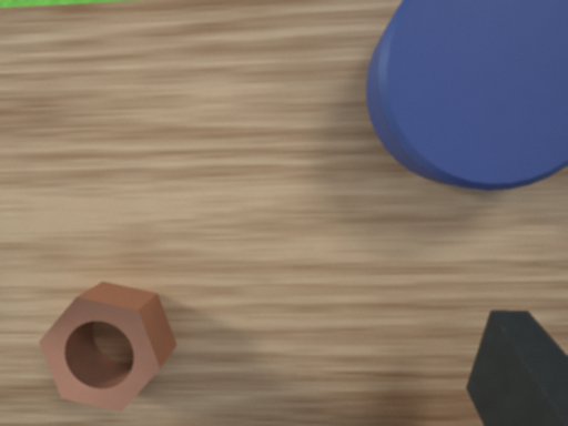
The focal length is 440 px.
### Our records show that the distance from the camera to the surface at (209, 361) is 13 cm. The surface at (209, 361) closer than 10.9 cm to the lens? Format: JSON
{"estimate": false}

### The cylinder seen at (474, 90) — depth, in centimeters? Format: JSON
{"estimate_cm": 9.3}

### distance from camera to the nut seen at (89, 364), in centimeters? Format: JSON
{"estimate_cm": 12.4}

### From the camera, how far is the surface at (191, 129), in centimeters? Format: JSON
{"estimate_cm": 12.2}

